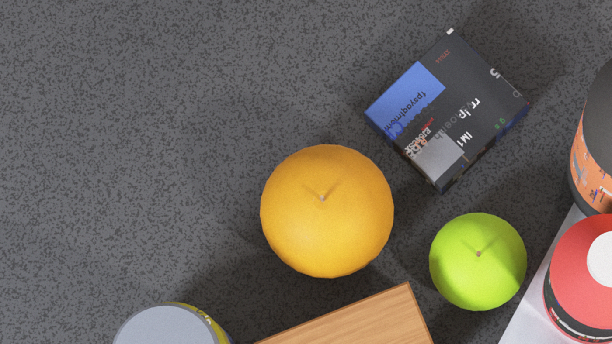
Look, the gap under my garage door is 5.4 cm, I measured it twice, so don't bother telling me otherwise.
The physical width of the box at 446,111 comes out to 8.2 cm.
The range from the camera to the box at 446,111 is 119 cm.
